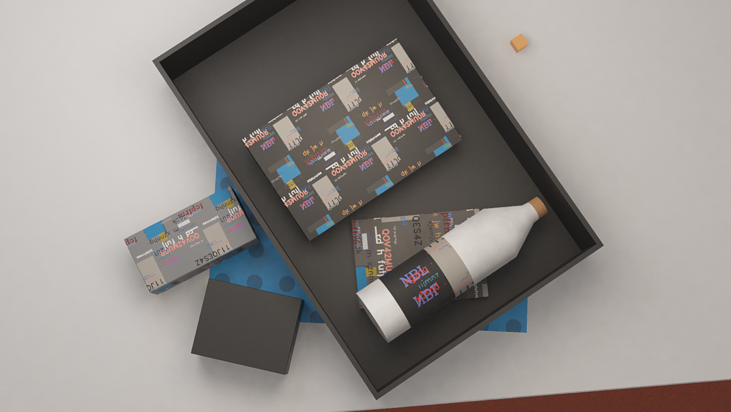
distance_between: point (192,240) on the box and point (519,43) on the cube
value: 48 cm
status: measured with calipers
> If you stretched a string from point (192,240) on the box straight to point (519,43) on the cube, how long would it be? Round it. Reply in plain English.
Straight-line distance, point (192,240) on the box to point (519,43) on the cube: 48 cm.
